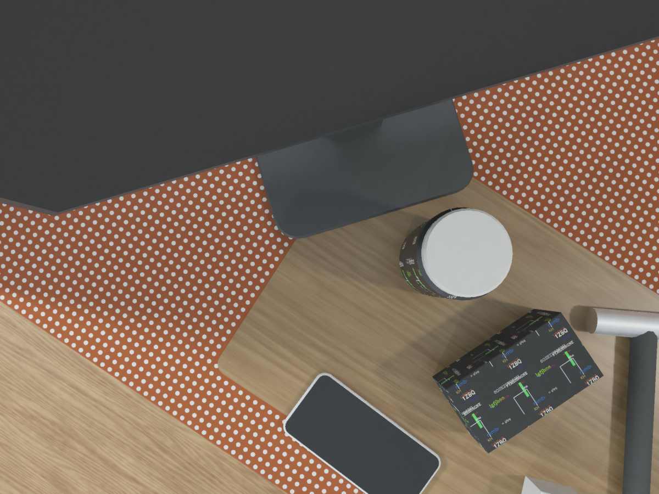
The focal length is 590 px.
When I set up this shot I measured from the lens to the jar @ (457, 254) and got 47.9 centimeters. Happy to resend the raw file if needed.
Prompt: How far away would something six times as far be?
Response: 287.4 centimeters

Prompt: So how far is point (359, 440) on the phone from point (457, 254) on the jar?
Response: 24.3 centimeters

